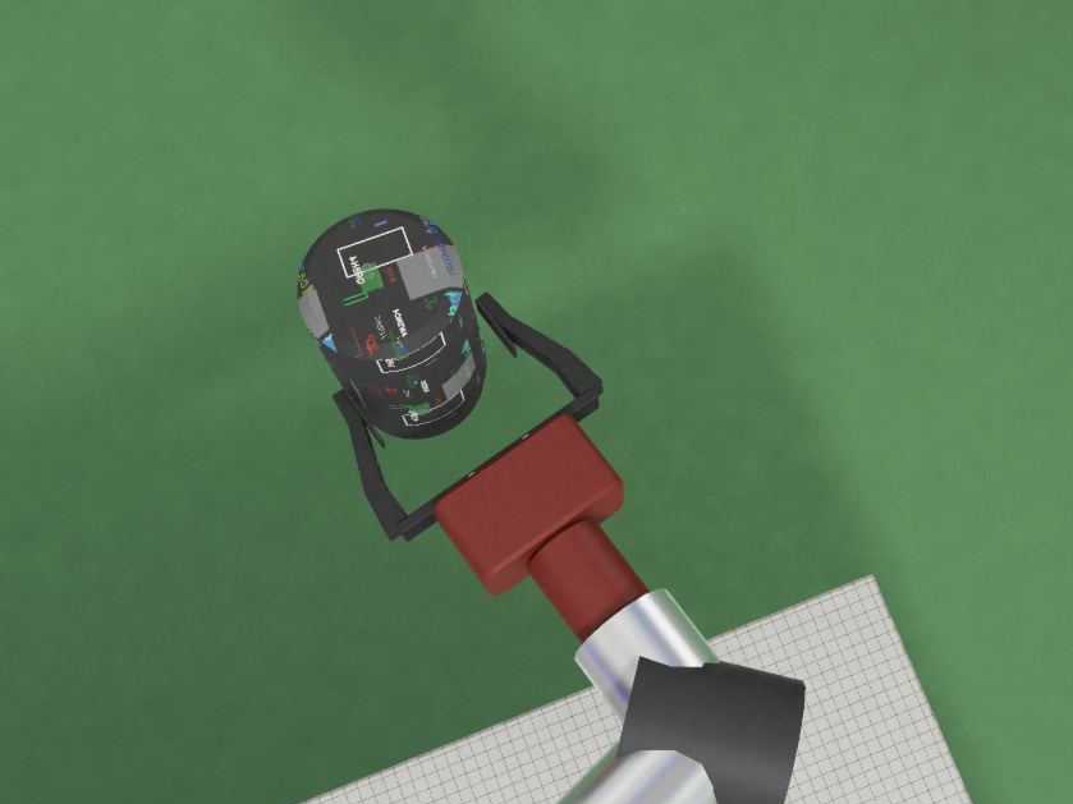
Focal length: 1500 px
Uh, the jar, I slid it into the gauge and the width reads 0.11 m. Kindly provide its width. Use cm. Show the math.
Actual span ~ 11.0 cm (from the question)
Answer: 11.0 cm
